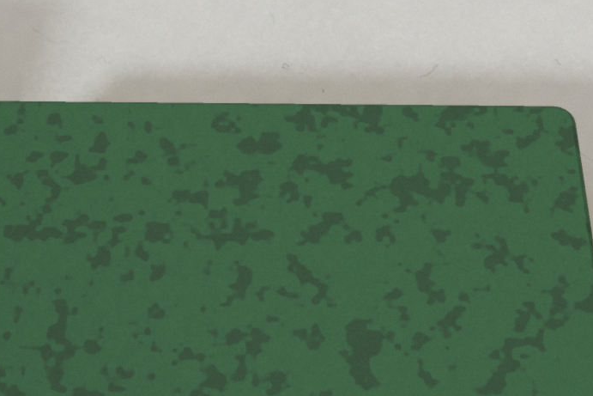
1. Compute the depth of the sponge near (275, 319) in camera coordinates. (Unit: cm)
20 centimeters
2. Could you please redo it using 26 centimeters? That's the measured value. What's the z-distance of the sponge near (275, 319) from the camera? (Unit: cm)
26 centimeters
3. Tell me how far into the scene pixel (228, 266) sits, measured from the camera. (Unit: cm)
27 centimeters
